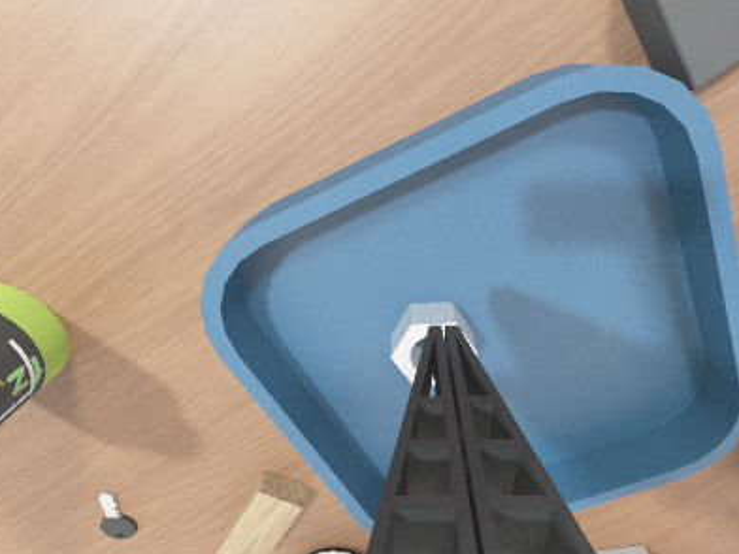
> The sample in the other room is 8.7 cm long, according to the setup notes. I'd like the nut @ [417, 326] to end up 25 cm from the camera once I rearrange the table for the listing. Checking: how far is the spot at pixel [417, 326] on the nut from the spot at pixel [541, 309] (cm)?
The segment joining the spot at pixel [417, 326] on the nut and the spot at pixel [541, 309] has a length of 5.9 cm.
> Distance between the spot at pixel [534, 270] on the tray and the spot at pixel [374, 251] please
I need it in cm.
The 3D distance between the spot at pixel [534, 270] on the tray and the spot at pixel [374, 251] comes to 6.9 cm.
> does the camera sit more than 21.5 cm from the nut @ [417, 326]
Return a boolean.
false
